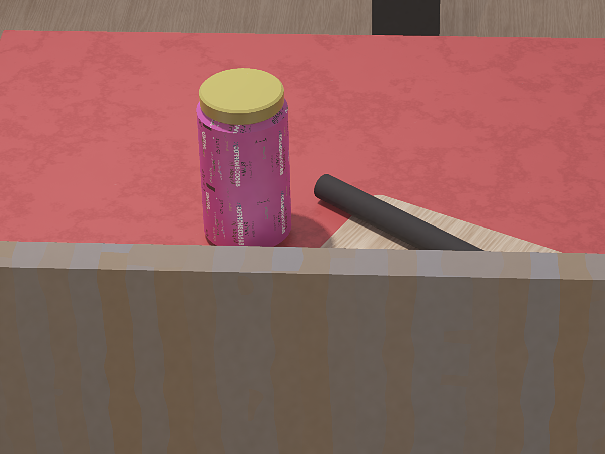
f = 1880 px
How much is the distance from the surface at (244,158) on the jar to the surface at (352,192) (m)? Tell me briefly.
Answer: The surface at (244,158) on the jar and the surface at (352,192) are 0.14 meters apart.
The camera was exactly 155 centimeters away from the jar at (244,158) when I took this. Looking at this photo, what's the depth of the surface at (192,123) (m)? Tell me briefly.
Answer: The distance from the camera to the surface at (192,123) is 1.78 meters.
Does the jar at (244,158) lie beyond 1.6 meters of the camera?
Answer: no
